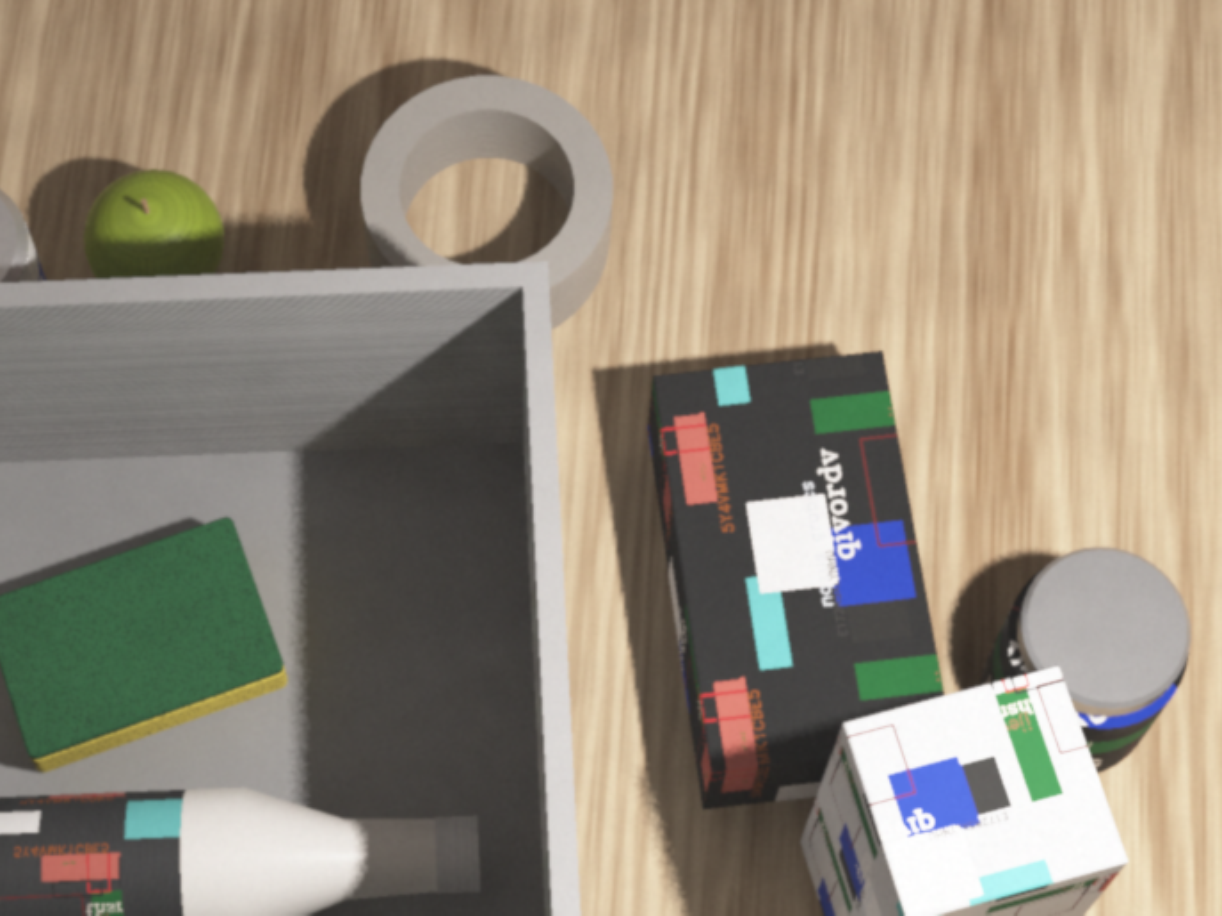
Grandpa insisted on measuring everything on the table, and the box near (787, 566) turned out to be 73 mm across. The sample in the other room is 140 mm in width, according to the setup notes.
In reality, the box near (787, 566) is 73 mm wide.
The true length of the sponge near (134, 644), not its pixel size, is 79 mm.
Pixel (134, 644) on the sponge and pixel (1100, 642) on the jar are 285 mm apart.
